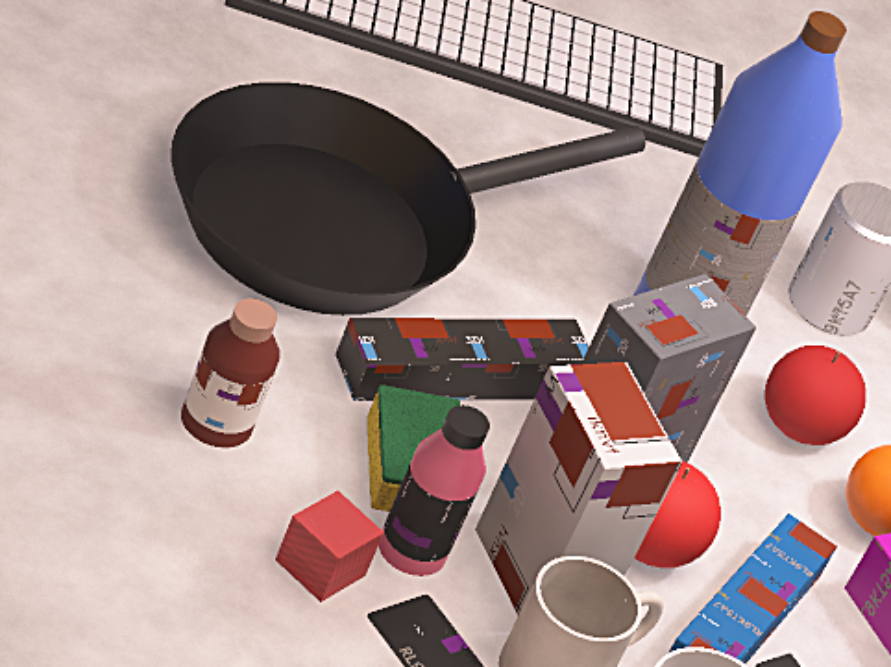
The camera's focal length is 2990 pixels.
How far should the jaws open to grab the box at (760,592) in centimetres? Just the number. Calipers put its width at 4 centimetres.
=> 4
